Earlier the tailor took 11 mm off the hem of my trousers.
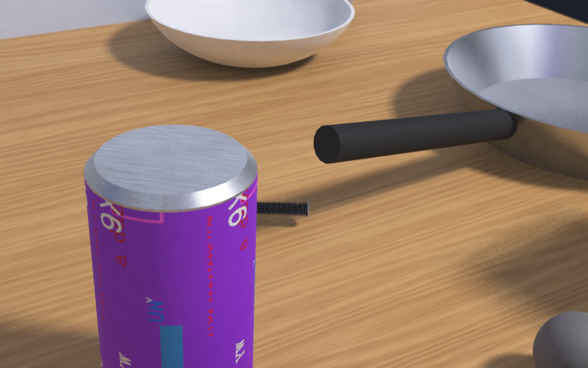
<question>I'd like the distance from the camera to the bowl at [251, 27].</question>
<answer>816 mm</answer>
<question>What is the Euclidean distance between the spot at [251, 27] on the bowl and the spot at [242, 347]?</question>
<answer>526 mm</answer>
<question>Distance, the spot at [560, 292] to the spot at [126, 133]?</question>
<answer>262 mm</answer>
